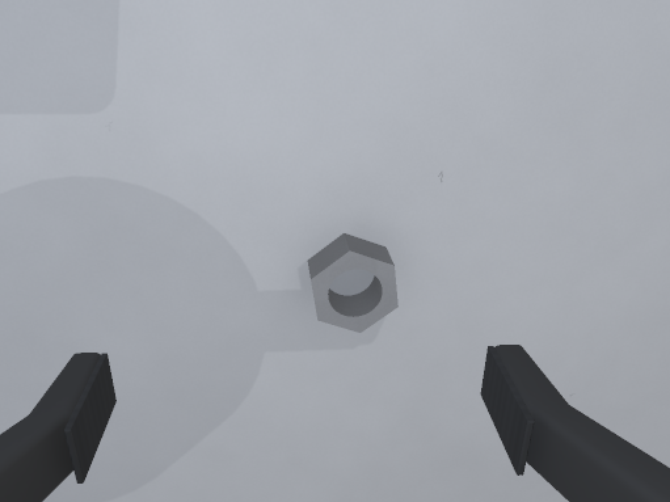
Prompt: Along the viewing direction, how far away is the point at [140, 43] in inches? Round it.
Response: Around 6 in.

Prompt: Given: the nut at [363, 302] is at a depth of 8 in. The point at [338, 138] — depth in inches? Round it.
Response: Around 7 in.

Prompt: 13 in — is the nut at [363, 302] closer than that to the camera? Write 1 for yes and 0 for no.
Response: 1

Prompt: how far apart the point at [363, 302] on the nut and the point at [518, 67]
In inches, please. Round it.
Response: Around 3 in.

